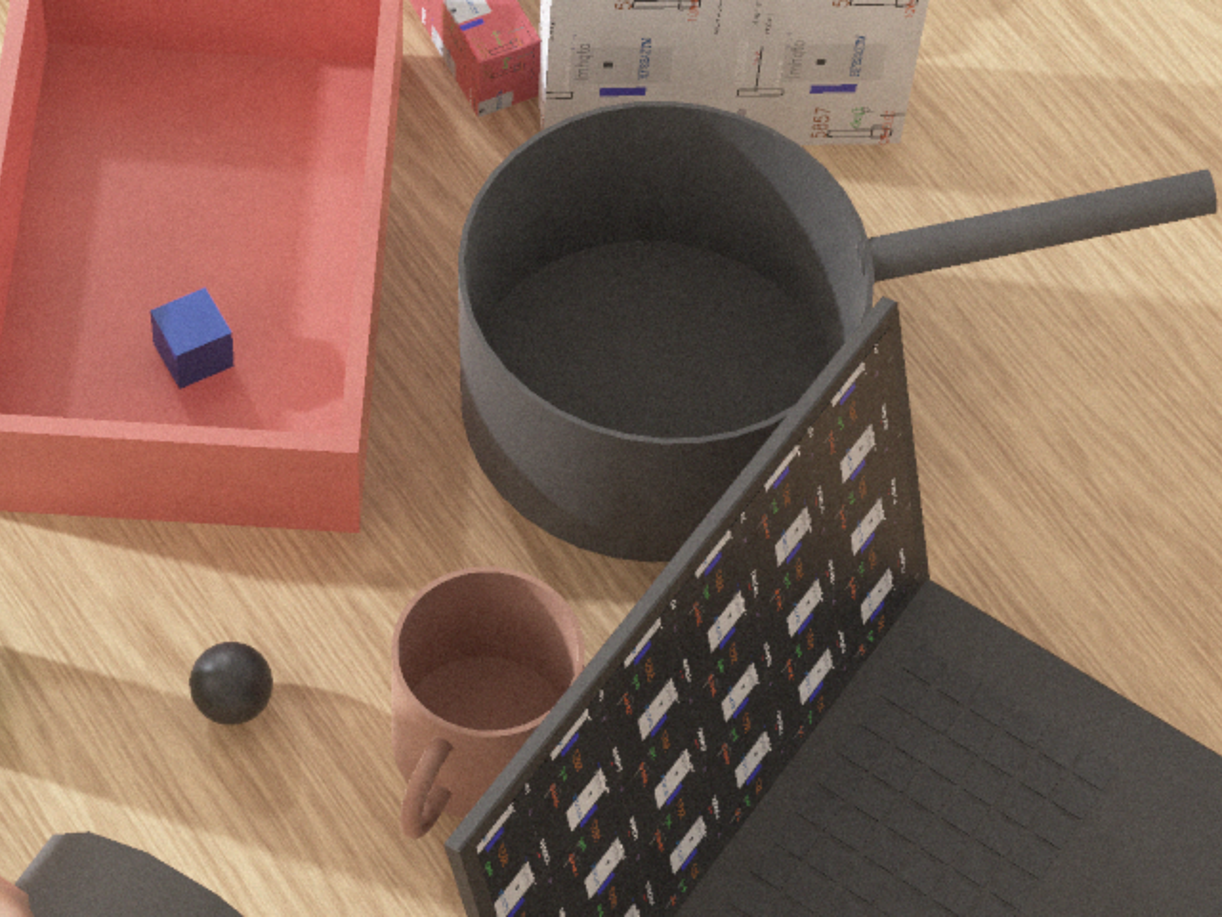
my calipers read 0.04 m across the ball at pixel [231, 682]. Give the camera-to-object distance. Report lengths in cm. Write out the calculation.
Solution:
Real span ≈ 4.0 cm (given)
Edges: (189, 683), (272, 683)
Apparent span = 272 - 189 = 83 px
Focal length ≈ 3530 px
Distance = focal length × real span / apparent span = 3530 × 4.0 / 83 = 170.1 cm
